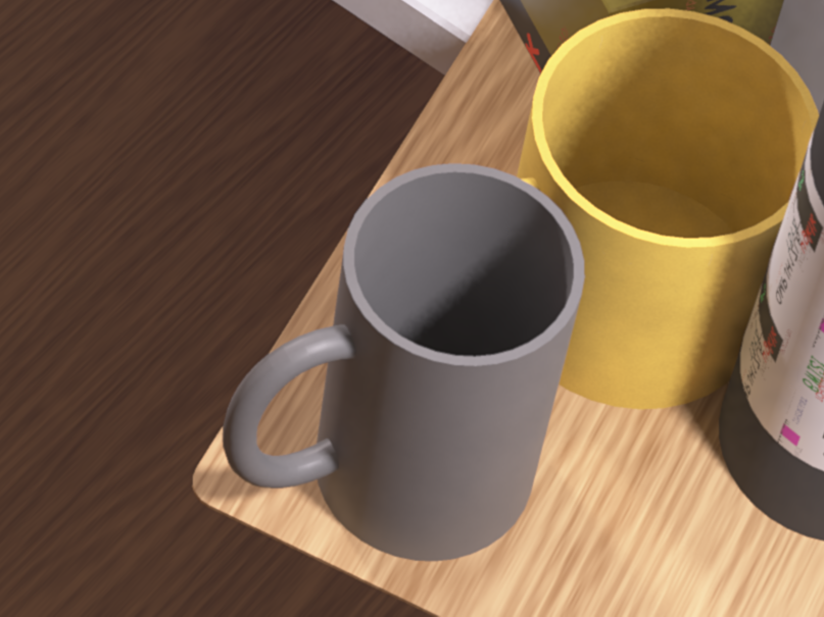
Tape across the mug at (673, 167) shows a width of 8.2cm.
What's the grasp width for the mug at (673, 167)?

8.2cm wide.

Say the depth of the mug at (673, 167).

Depth: 106.8cm.

